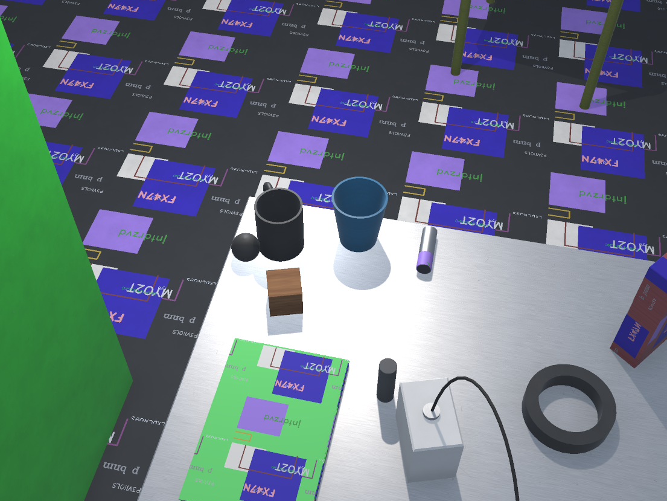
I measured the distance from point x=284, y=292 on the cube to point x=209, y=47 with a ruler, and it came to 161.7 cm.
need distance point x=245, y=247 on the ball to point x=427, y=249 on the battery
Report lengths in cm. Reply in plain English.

The vector from point x=245, y=247 on the ball to point x=427, y=249 on the battery has a length of 24.7 cm.

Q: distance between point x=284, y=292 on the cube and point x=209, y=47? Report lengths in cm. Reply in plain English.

Taking depth into account, point x=284, y=292 on the cube and point x=209, y=47 are 161.7 cm apart.

